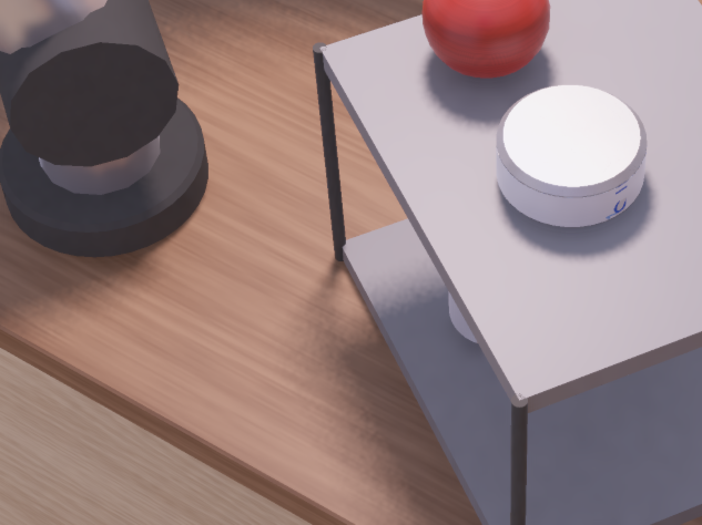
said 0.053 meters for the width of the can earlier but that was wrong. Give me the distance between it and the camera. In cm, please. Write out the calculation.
Physical span: about 8.3 cm
Edge pixels: (496, 156), (645, 156)
Span in the image = 645 - 496 = 149 px
Focal length: about 1970 px
Depth = focal length * physical span / span in the image = 1970 * 8.3 / 149 = 109.7 cm
